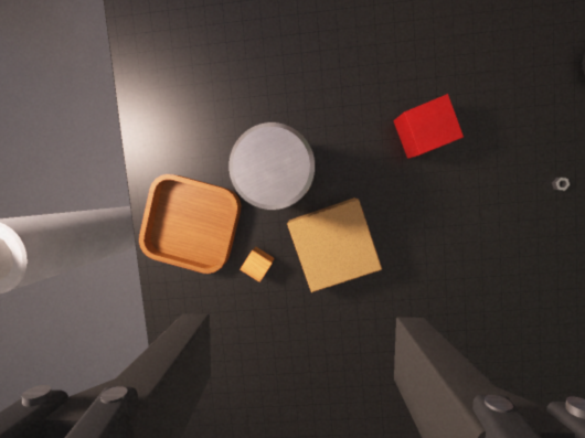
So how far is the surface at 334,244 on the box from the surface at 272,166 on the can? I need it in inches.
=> Looks like 4.7 inches.
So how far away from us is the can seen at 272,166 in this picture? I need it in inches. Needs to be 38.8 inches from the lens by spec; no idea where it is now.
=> Roughly 11.5 inches.
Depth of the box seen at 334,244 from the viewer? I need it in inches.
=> Approximately 14.4 inches.
